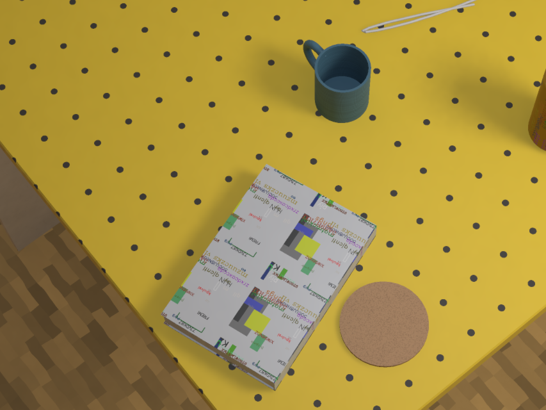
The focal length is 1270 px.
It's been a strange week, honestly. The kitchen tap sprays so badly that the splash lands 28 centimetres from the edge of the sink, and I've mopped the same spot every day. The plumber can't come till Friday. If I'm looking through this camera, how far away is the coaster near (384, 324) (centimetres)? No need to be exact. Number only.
145

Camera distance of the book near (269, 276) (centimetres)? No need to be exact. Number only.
145

